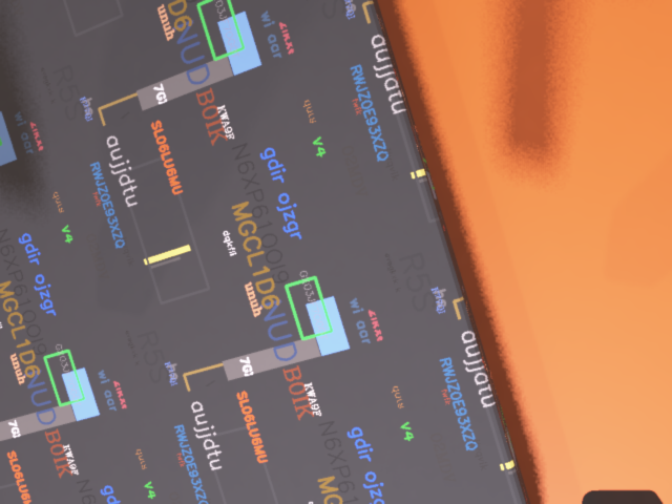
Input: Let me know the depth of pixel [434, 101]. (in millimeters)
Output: 160
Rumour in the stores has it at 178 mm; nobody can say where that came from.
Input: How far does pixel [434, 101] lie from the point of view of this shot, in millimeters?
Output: 160
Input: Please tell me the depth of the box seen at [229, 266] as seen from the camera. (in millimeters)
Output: 143
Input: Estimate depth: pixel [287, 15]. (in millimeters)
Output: 135
